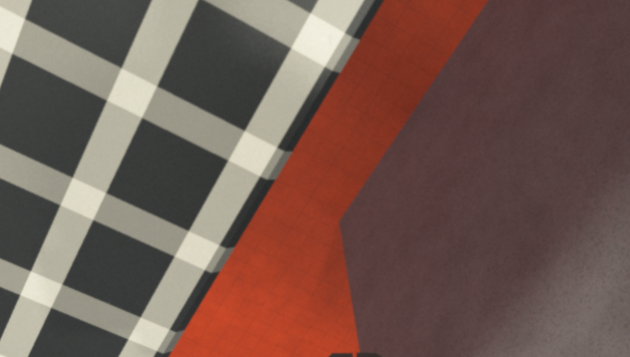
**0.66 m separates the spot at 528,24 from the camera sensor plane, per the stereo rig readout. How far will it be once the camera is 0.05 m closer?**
0.61 m

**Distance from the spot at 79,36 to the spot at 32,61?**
approximately 0.01 m

